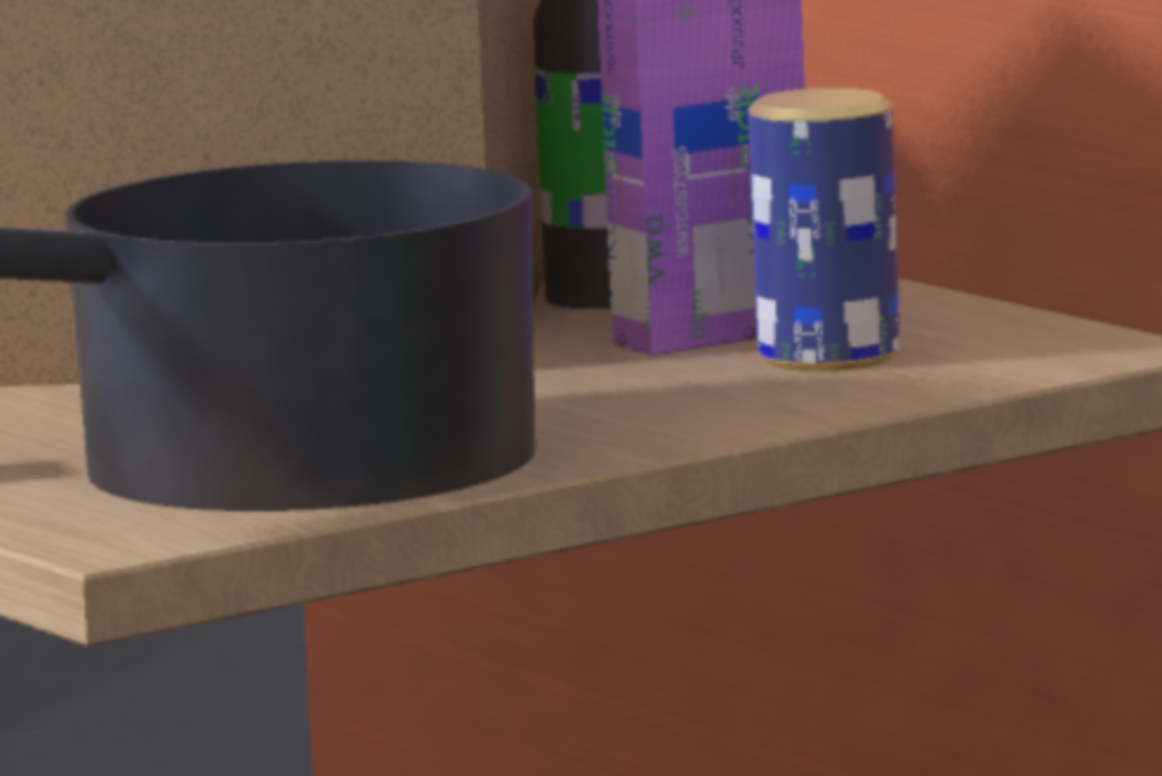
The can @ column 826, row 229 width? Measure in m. Just about 0.06 meters.
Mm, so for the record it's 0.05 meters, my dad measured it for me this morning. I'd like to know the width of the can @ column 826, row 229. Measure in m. Using the given value, 0.05 meters.
